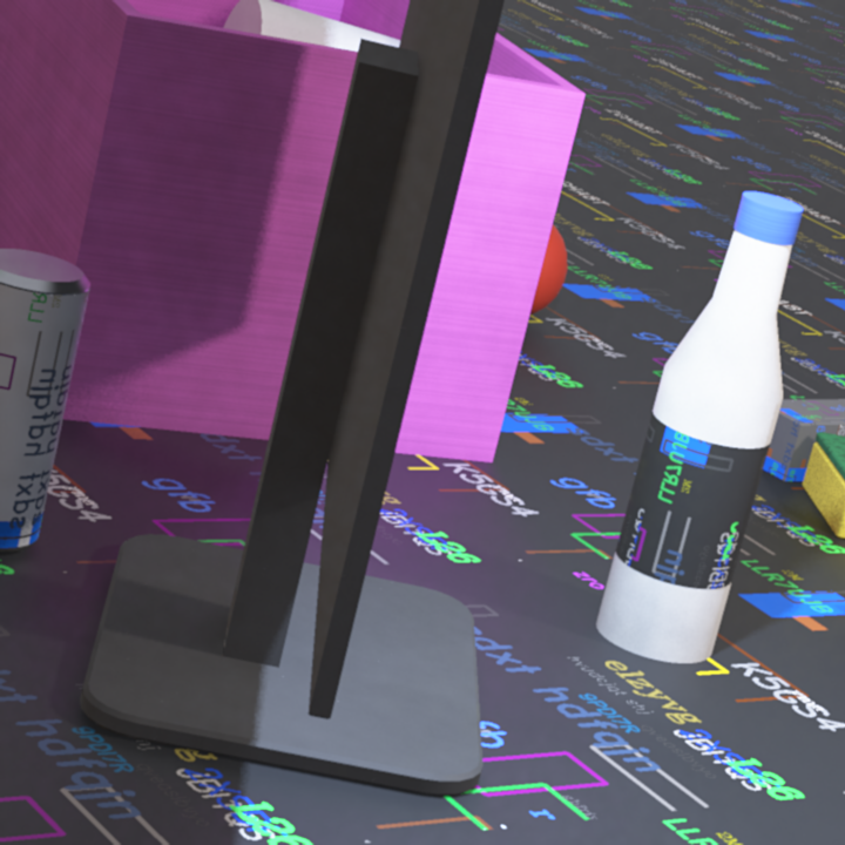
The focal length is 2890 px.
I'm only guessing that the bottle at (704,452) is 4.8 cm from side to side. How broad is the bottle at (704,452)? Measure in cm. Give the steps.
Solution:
Distance ≈ 140.9 cm
Edges: (652, 410), (770, 442)
Size in the image = √((770 - 652)² + (442 - 410)²) = 122 px
Physical size = distance · size in the image / focal length = 140.9 · 122 / 2890 = 5.9 cm
